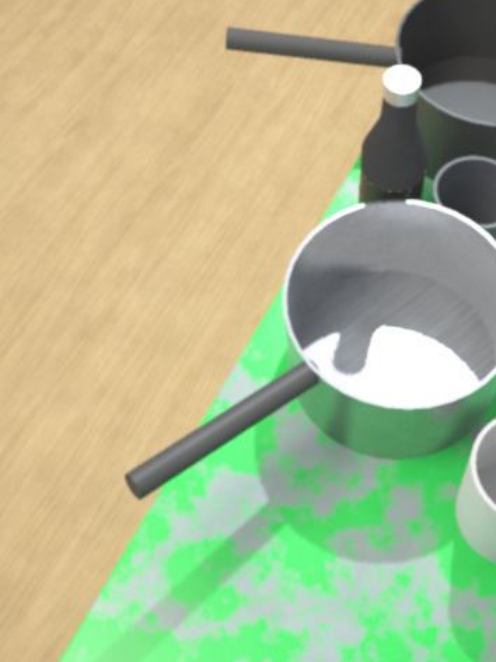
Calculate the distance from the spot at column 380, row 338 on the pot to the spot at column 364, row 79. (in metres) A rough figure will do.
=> It comes to 1.16m.
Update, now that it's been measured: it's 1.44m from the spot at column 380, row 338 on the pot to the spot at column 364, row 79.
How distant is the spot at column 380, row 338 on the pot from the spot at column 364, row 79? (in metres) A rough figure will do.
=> No need to estimate: it's 1.44m.
